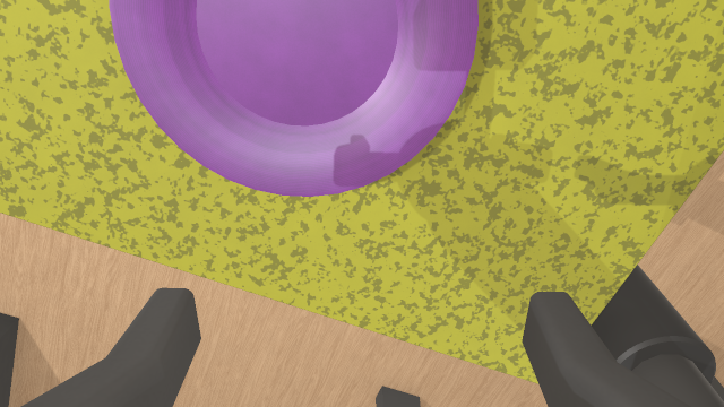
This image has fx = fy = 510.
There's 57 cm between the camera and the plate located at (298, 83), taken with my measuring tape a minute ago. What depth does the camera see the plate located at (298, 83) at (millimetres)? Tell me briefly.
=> The plate located at (298, 83) sits 570 mm from the camera.
